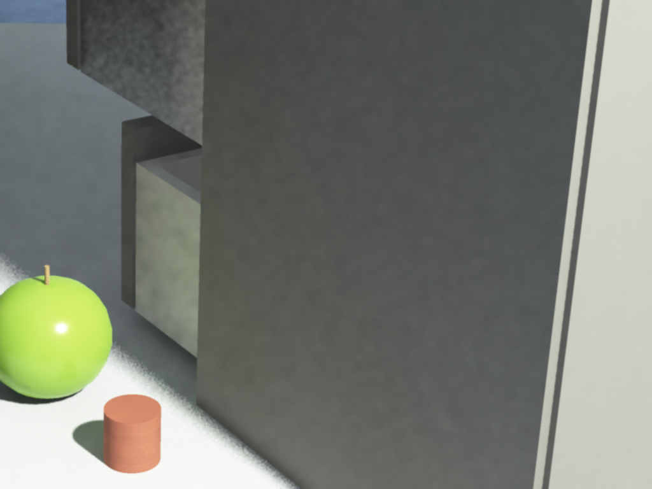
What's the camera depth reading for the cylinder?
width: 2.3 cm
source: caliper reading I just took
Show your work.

True span ≈ 2.3 cm (given)
Edge pixels: (103, 433), (160, 433)
Apparent span = 160 - 103 = 57 px
Focal length ≈ 1760 px
Depth = focal length * true span / apparent span = 1760 * 2.3 / 57 = 71.0 cm
